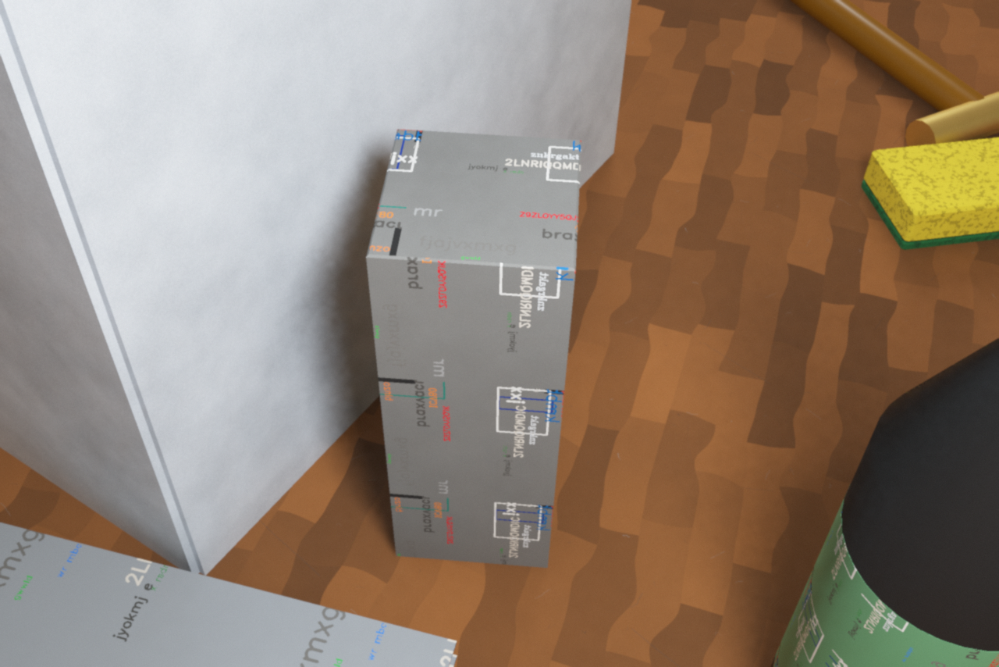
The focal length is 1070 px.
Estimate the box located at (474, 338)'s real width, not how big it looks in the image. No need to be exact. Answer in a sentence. The true width of the box located at (474, 338) is 7cm.
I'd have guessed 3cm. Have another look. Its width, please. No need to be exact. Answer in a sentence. The true width of the box located at (474, 338) is 7cm.
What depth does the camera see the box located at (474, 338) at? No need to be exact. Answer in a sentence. The distance between the lens and the box located at (474, 338) is 39cm.
